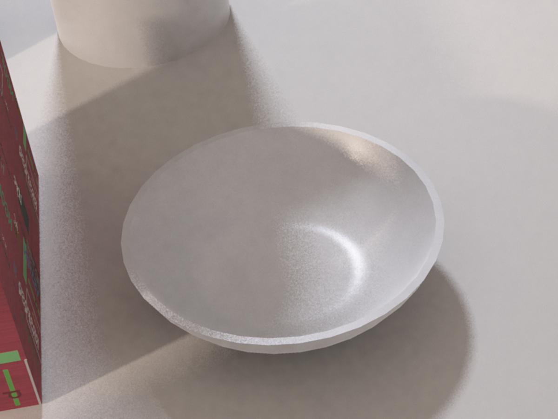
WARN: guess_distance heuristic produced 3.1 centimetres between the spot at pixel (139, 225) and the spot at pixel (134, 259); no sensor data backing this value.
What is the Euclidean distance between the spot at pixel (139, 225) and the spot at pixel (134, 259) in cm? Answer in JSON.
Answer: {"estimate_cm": 2}
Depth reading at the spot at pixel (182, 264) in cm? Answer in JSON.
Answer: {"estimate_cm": 45.5}
